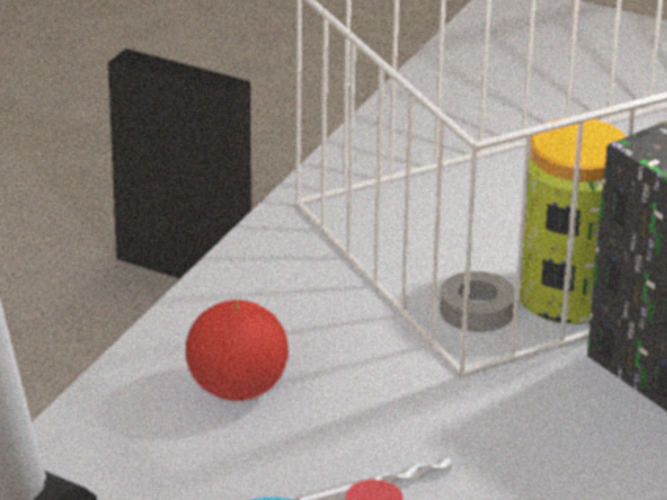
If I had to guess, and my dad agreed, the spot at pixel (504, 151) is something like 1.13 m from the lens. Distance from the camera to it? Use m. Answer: 2.04
